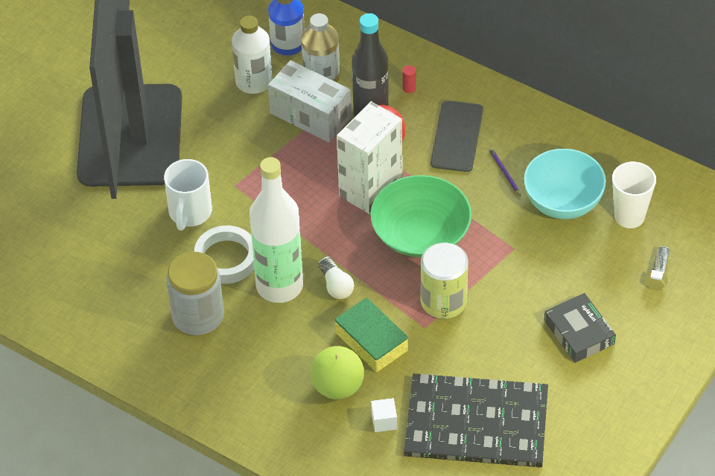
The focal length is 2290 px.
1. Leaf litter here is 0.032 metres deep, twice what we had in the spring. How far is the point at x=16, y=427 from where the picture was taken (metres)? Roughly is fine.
4.4
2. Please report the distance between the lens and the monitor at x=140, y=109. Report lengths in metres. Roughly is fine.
3.8
